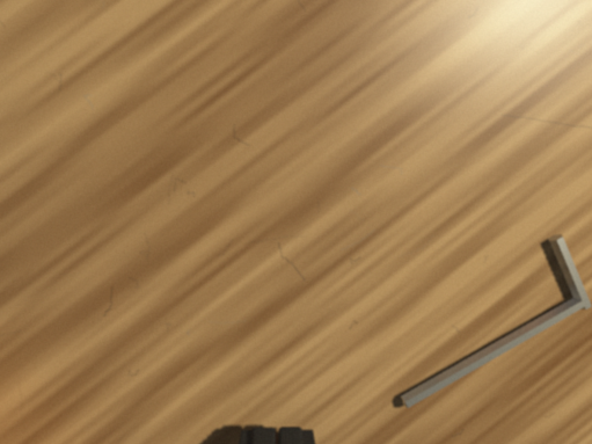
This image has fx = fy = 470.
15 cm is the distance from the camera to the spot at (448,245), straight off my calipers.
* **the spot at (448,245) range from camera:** 15 cm
